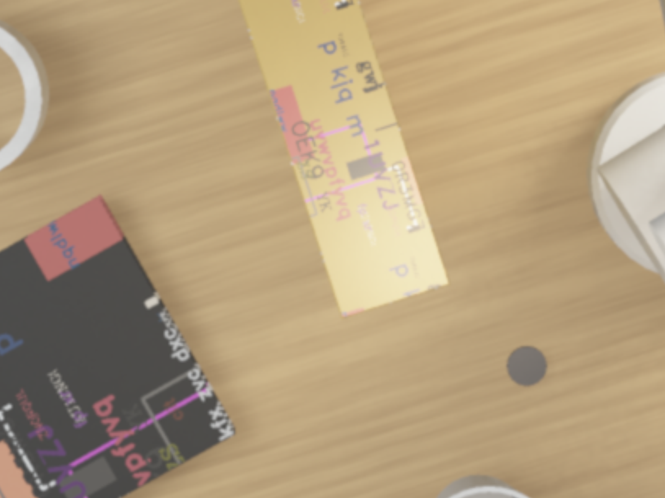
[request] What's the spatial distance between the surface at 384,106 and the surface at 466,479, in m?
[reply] 0.37 m.
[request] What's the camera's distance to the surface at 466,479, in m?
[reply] 1.64 m.
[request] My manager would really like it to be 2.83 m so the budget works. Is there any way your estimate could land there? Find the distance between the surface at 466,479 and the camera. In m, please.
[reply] 1.64 m.
